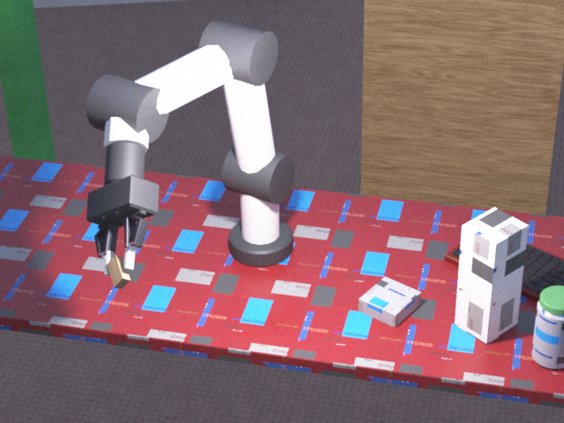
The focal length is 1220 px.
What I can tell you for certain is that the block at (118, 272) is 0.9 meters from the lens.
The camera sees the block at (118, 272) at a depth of 0.9 meters.
